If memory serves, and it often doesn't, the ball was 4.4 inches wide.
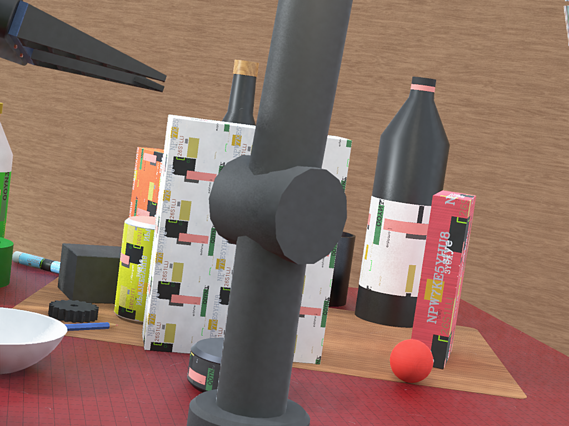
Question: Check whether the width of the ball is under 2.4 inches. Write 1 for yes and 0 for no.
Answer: 1

